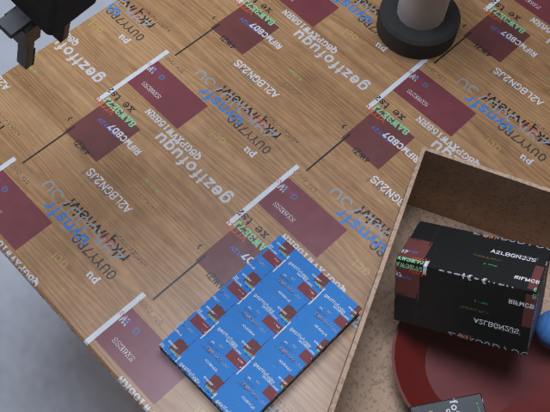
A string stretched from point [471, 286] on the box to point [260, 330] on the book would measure 22.5 cm.
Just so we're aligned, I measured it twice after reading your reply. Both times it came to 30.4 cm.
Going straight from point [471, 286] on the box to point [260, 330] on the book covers 30.4 cm.
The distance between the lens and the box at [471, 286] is 98.6 cm.
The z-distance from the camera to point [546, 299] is 116.3 cm.
